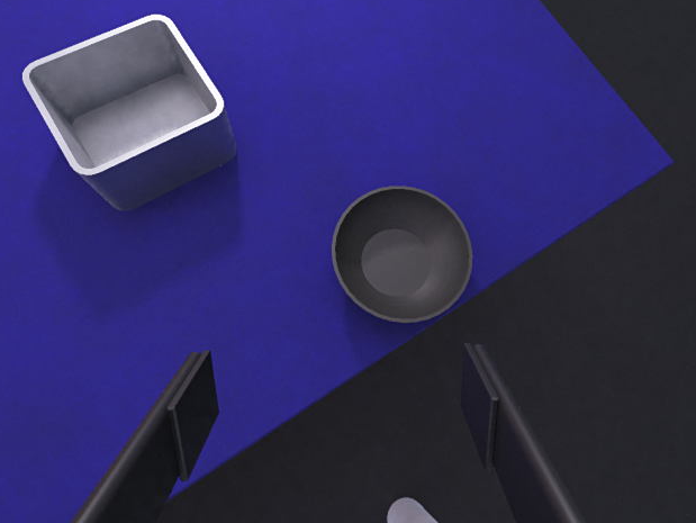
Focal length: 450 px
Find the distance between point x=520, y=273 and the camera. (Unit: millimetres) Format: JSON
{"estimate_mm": 1238}
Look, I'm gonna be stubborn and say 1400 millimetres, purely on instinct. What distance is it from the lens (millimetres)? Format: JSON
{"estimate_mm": 1238}
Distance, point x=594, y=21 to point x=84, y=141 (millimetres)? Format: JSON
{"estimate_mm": 1692}
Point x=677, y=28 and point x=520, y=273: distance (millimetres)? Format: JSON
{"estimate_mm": 1120}
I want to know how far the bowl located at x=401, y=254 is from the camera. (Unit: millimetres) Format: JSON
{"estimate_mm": 417}
